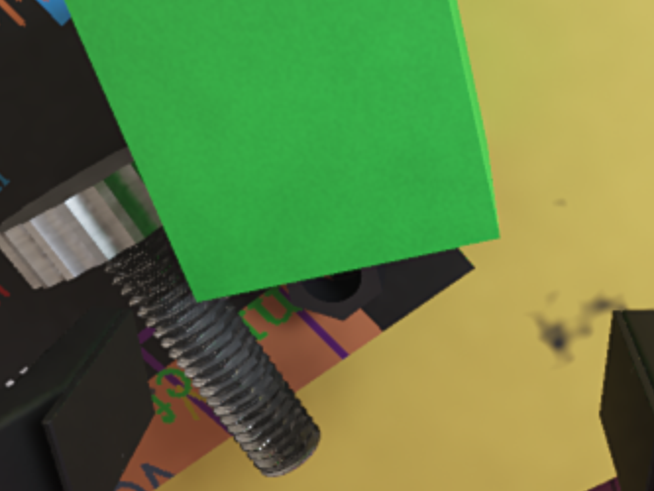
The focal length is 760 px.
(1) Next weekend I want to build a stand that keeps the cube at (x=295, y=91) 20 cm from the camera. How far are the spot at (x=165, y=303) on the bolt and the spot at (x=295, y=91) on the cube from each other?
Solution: approximately 5.8 cm
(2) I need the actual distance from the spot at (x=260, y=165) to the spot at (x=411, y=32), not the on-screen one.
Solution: approximately 2.8 cm
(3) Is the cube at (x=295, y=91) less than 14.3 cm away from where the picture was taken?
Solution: yes
